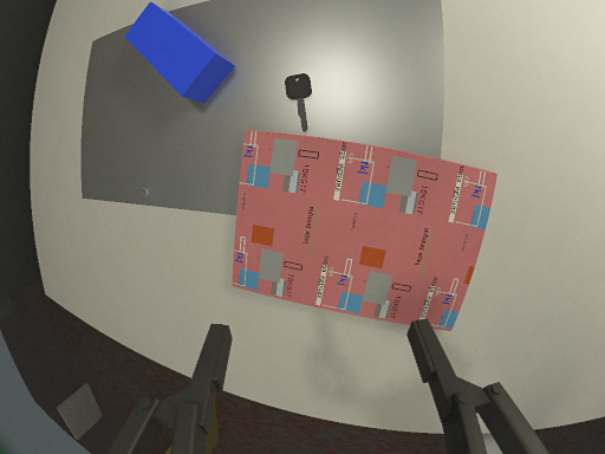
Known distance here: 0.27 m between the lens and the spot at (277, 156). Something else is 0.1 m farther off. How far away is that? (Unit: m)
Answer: 0.37 m.
